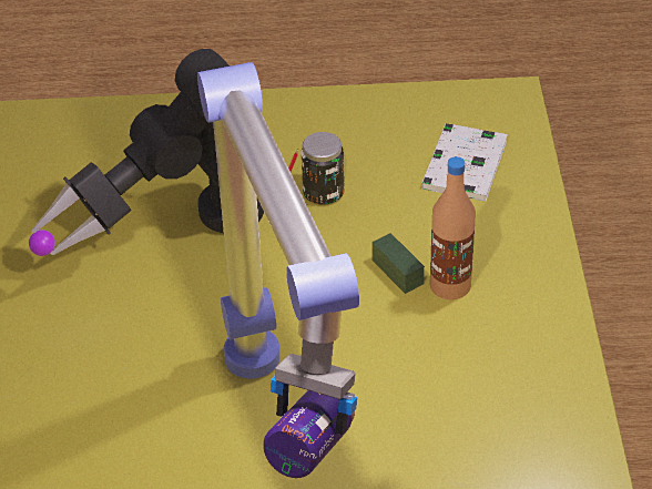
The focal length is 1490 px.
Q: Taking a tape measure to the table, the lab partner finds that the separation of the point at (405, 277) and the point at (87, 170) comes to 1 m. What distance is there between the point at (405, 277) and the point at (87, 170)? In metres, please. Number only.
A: 1
